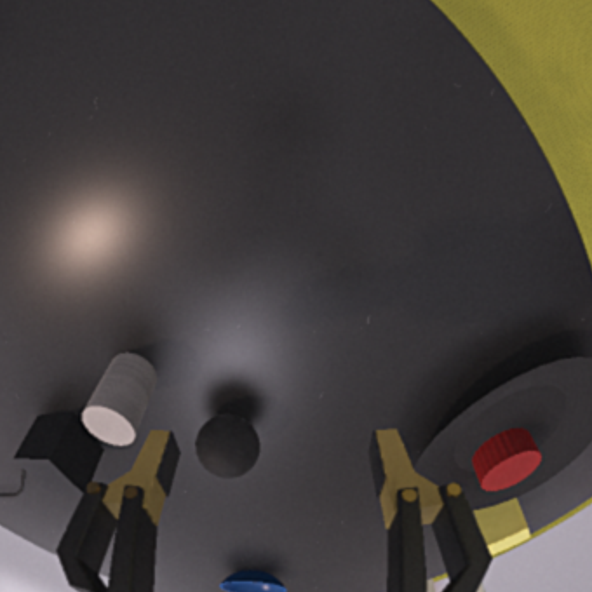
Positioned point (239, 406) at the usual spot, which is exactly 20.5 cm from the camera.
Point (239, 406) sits 20.5 cm from the camera.
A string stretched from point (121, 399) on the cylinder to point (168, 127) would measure 13.3 cm.
